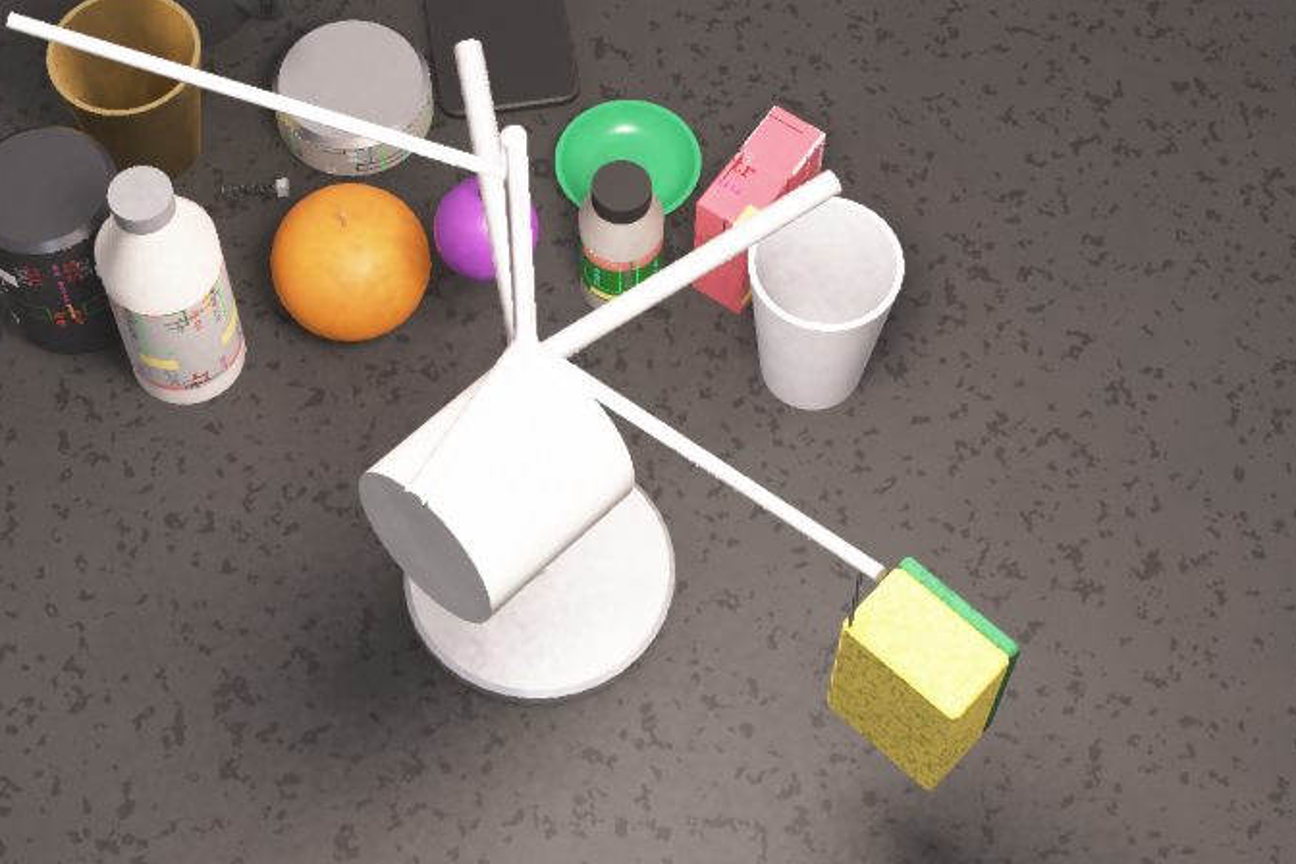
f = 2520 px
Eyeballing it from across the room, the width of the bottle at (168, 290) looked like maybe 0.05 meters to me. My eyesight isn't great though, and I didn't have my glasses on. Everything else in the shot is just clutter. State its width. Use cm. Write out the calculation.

Depth ~ 120.9 cm
Endpoints: (110, 303), (225, 264)
Span in pixels = sqrt((225 - 110)**2 + (303 - 264)**2) = 121 px
Physical span = depth * span in pixels / focal length = 120.9 * 121 / 2520 = 5.8 cm
